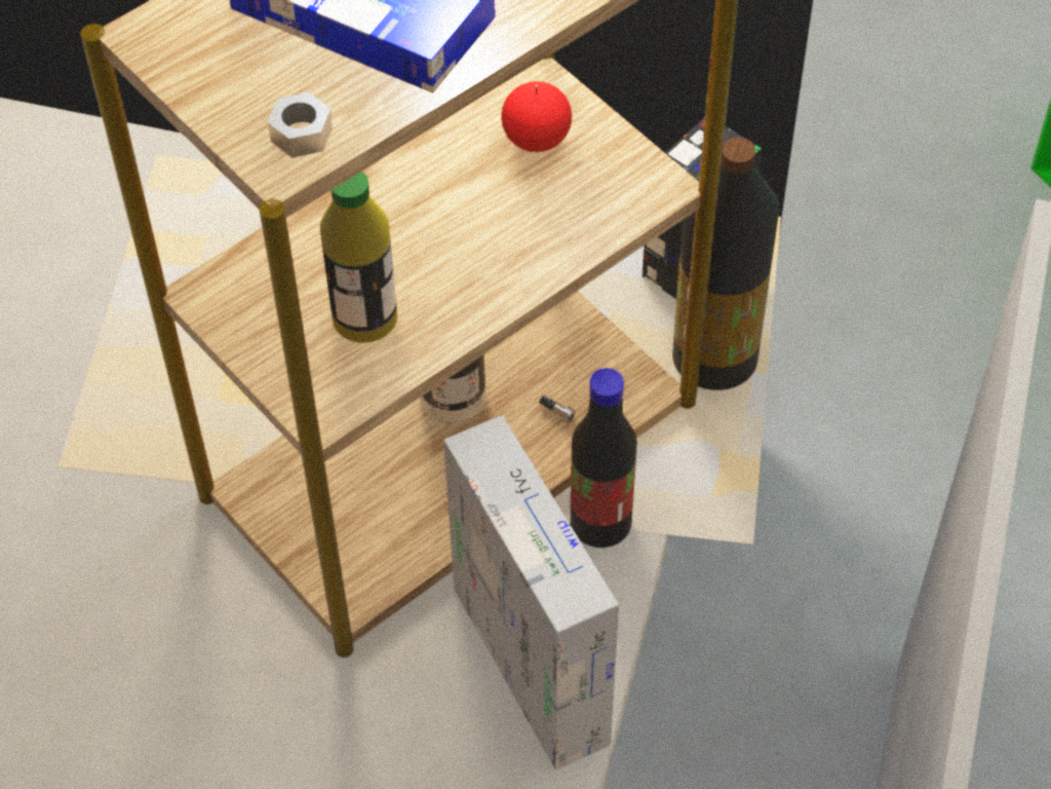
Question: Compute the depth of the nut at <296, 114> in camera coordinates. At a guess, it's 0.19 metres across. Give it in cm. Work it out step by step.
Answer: Actual size ≈ 4.3 cm
Edge pixels: (269, 131), (331, 119)
Apparent size = √((331 − 269)² + (131 − 119)²) = 63 px
Focal length ≈ 2060 px
Distance = focal length × actual size ÷ apparent size = 2060 × 4.3 ÷ 63 = 140.6 cm
